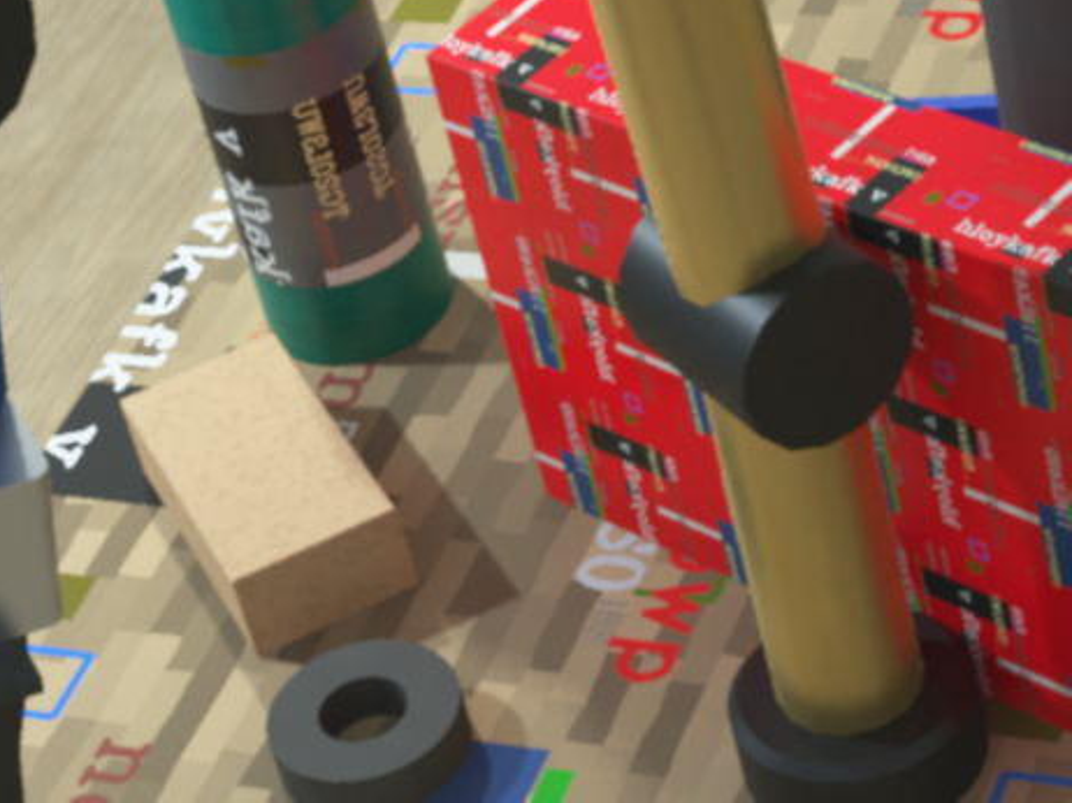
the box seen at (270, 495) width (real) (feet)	0.2
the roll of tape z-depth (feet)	4.6
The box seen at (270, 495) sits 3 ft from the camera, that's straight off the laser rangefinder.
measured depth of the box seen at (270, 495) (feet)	3
